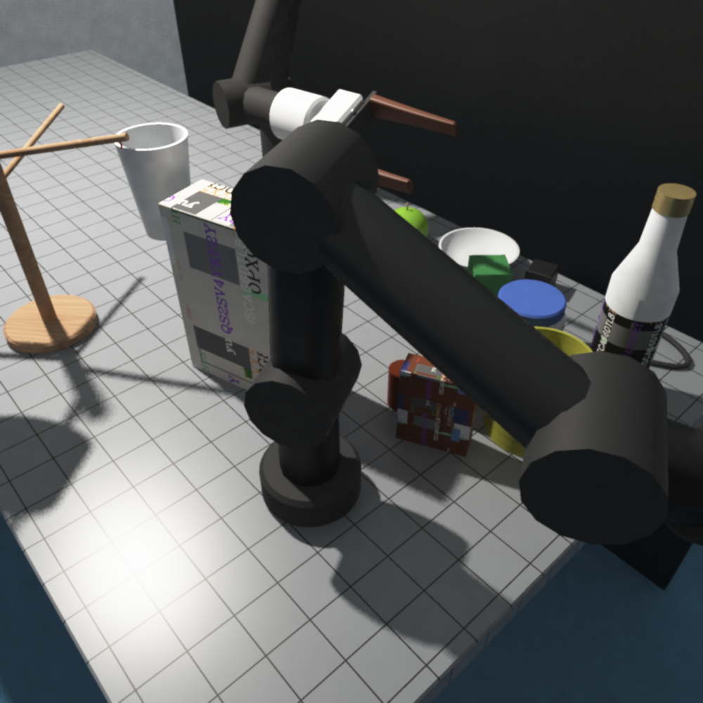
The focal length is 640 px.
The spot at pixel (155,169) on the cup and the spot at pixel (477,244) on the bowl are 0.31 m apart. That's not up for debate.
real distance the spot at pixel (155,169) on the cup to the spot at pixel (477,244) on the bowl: 0.31 m
